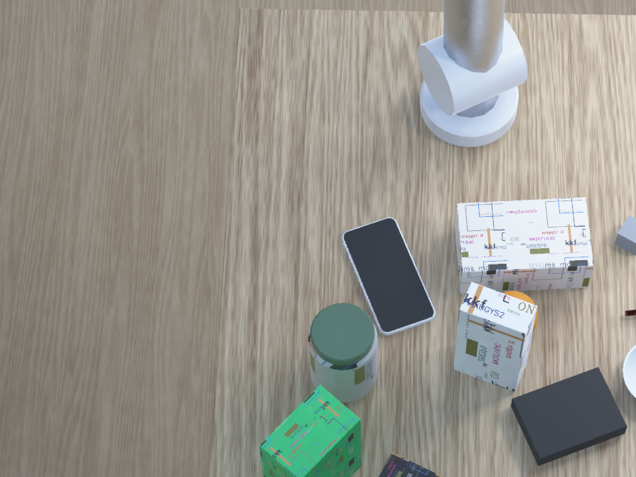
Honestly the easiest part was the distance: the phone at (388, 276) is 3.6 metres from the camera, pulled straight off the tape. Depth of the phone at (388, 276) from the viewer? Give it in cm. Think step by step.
Distance = 360.0 cm (from the question)
No estimate is needed, so the answer is 360.0 cm.
